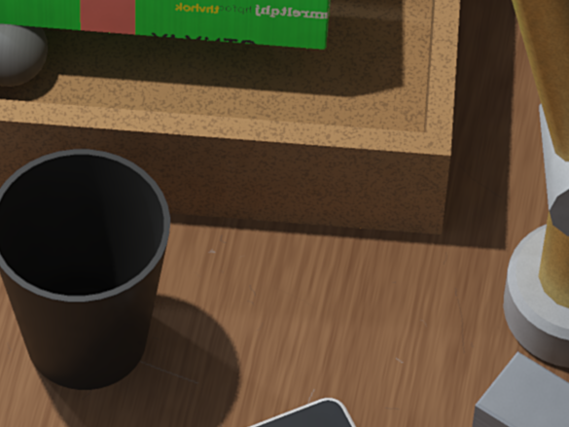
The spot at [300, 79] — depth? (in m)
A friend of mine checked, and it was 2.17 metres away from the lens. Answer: 2.17
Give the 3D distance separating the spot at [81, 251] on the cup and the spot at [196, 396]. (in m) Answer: 0.13
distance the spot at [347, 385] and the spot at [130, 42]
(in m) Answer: 0.32
